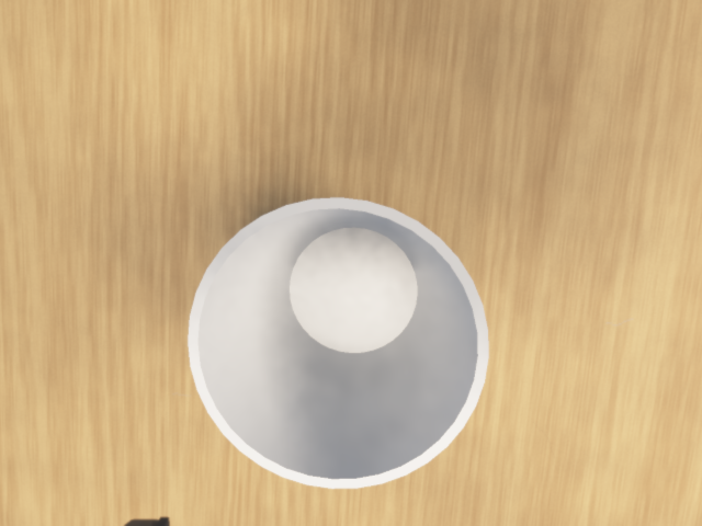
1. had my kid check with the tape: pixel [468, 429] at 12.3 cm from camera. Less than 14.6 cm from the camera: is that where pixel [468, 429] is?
Yes
